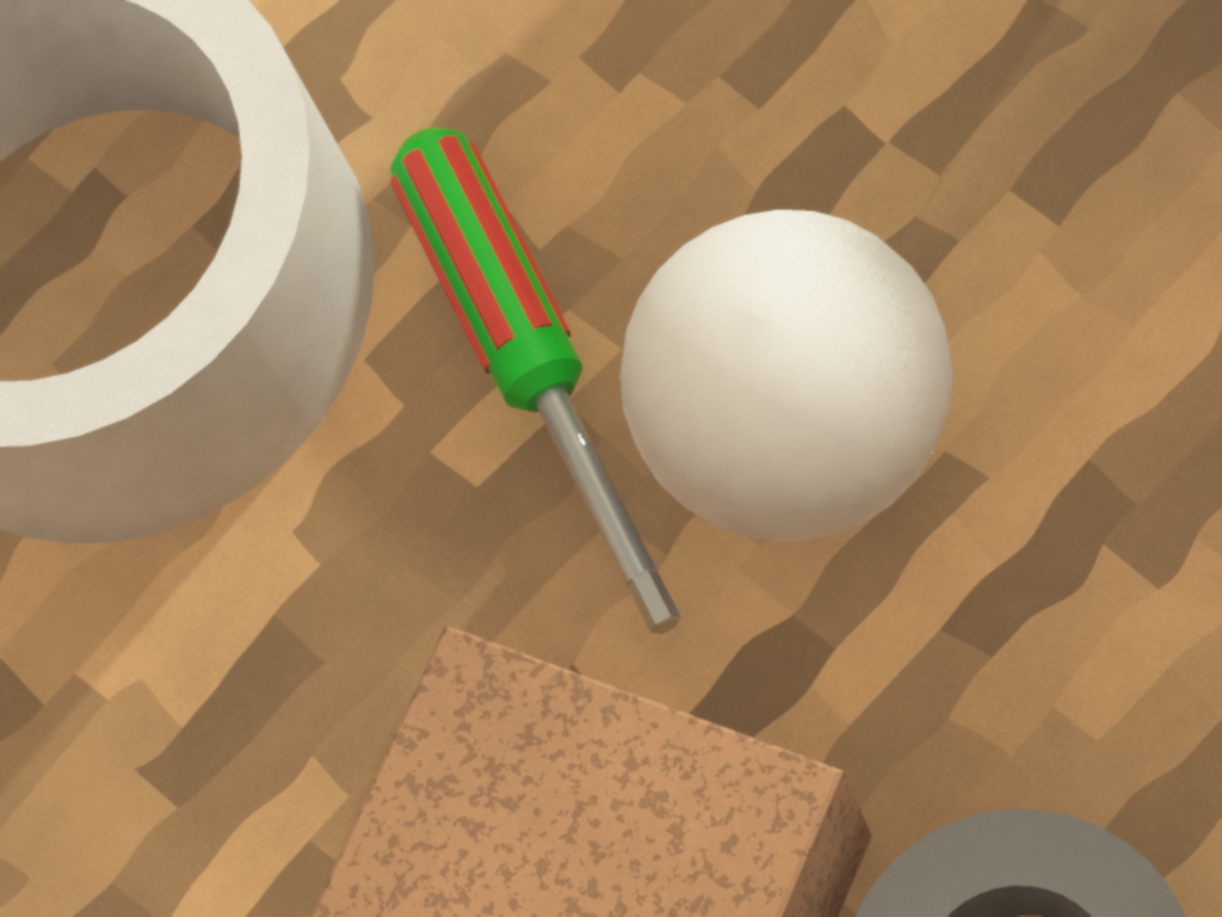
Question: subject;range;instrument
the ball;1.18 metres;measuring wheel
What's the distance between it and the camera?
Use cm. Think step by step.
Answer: Depth ≈ 118.0 cm (as stated)
Answer: 118.0 cm
